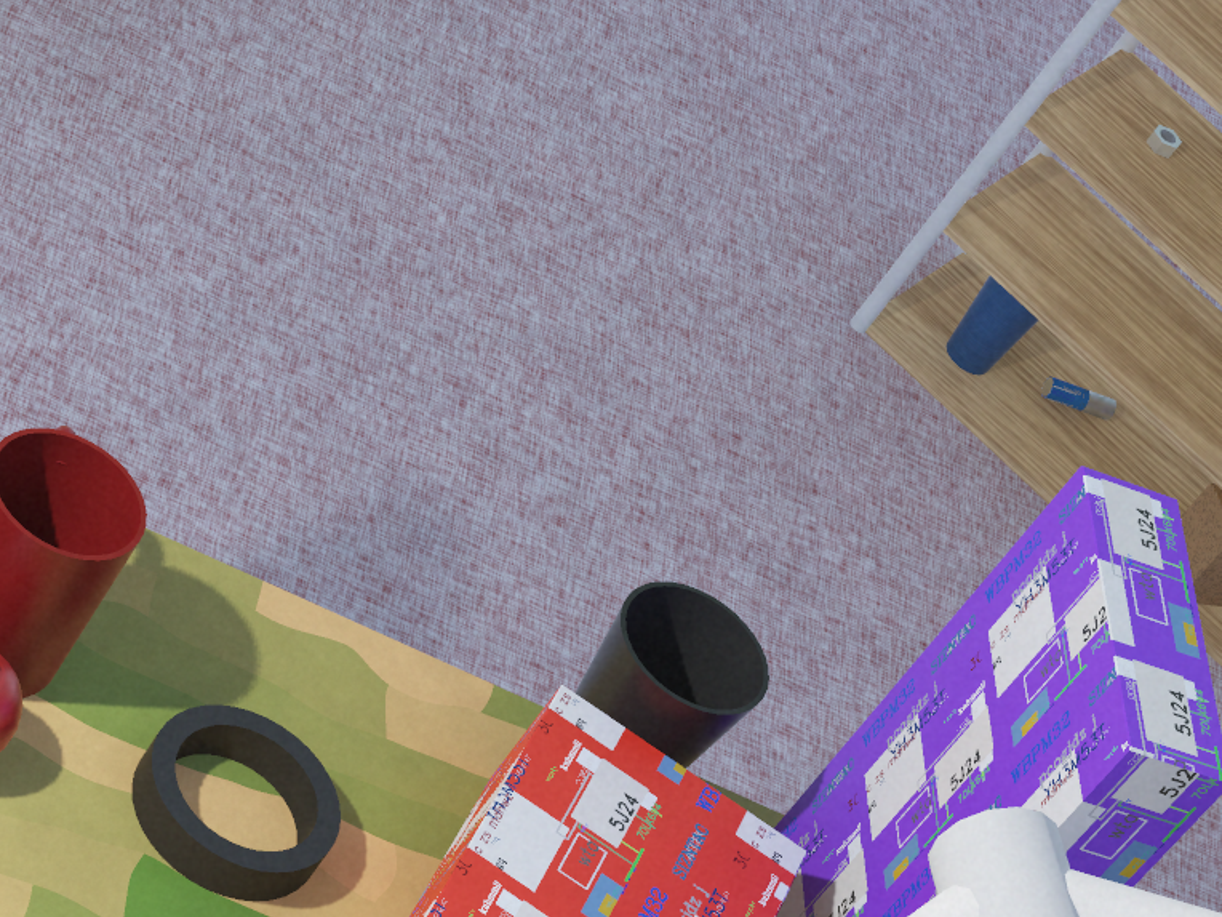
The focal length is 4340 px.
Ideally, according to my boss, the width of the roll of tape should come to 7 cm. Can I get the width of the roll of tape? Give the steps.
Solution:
Depth ≈ 208.5 cm
Edge pixels: (149, 746), (321, 860)
Apparent size = √((321 - 149)² + (860 - 746)²) = 206 px
True size = depth · apparent size / focal length = 208.5 · 206 / 4340 = 9.9 cm
